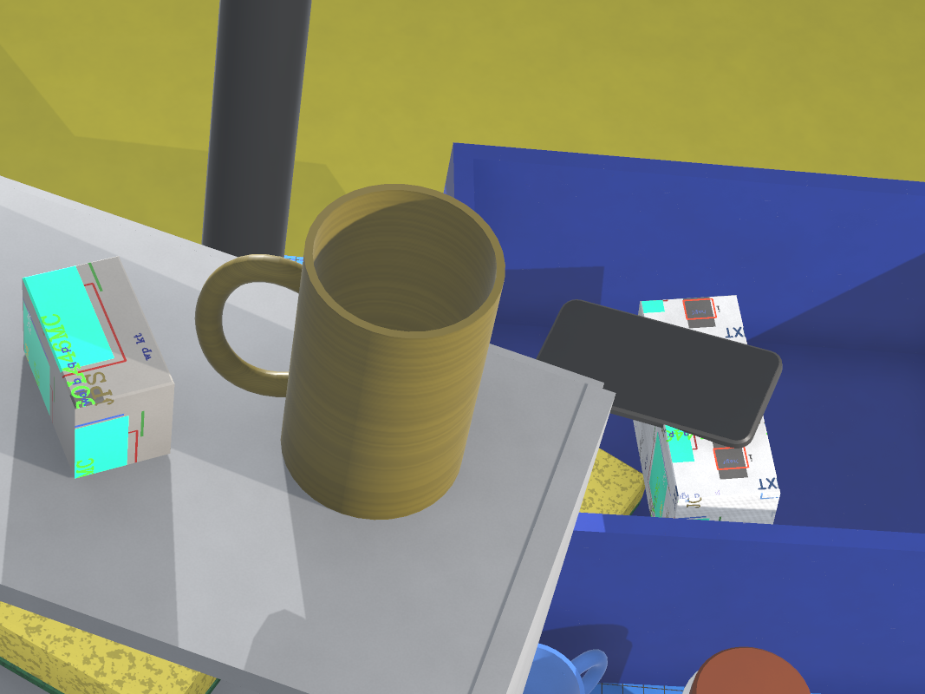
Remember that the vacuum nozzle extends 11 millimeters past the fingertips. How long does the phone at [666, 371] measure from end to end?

about 151 millimeters

